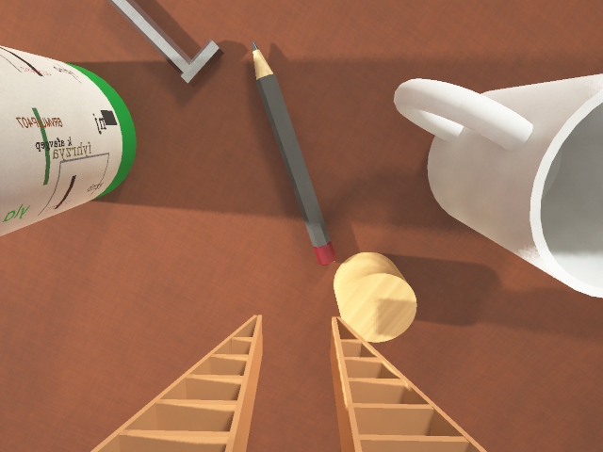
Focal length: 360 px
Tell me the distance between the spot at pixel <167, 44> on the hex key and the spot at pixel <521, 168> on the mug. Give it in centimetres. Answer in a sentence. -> The distance from the spot at pixel <167, 44> on the hex key to the spot at pixel <521, 168> on the mug is 14.7cm.
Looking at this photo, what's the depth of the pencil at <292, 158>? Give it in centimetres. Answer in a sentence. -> The range from the camera to the pencil at <292, 158> is 17.1cm.
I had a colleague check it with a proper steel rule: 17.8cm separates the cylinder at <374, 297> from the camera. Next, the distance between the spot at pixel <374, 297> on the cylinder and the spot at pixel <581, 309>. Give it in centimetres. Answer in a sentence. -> A straight line from the spot at pixel <374, 297> on the cylinder to the spot at pixel <581, 309> would be 13.8cm long.
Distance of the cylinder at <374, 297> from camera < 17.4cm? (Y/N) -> N
